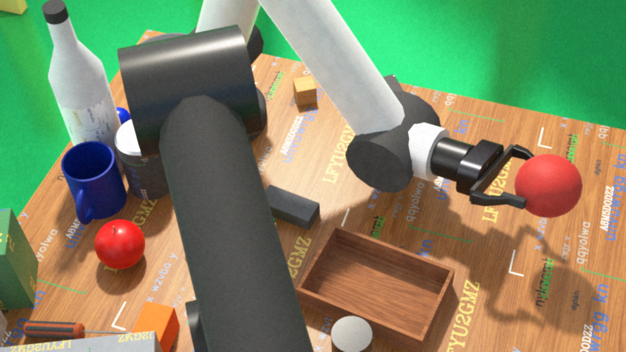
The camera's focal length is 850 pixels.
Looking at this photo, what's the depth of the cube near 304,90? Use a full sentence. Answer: Along the camera's viewing axis, the cube near 304,90 is 136 cm out.
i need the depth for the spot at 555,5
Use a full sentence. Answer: The spot at 555,5 has a depth from the camera of 244 cm.
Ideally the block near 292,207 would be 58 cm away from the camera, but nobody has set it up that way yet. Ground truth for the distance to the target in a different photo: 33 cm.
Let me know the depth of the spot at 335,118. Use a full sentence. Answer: The depth at the spot at 335,118 is 136 cm.
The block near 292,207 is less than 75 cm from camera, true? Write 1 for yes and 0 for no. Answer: 0
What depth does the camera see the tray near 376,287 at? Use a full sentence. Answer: The z-distance from the camera to the tray near 376,287 is 115 cm.
